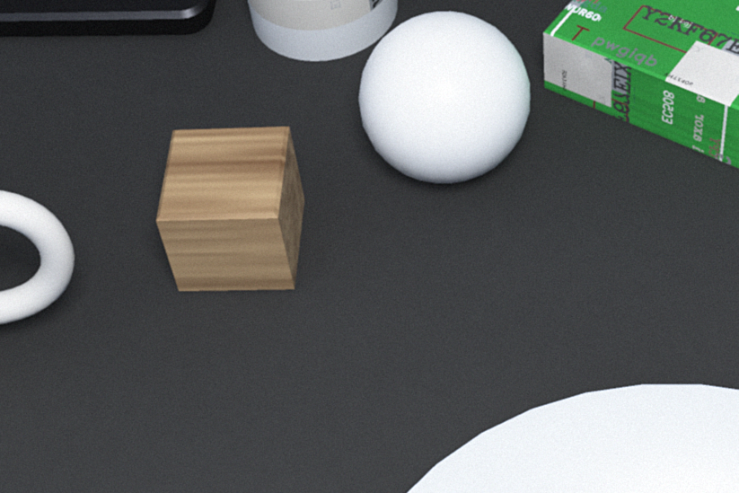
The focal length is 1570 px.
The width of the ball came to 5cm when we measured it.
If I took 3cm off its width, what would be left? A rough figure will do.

2cm.

